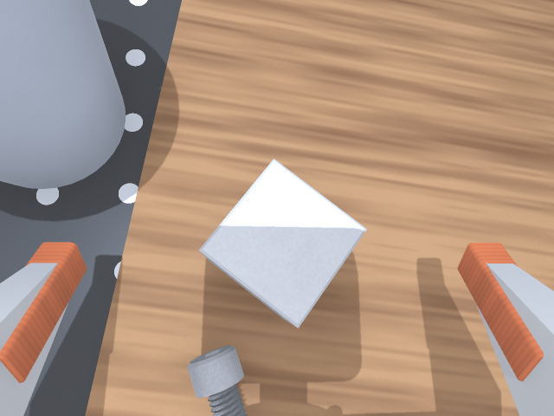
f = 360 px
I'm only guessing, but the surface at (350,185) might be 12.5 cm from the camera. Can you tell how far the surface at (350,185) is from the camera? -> The surface at (350,185) sits about 13.9 cm away.
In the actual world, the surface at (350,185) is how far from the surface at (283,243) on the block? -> The distance is about 5.2 cm.
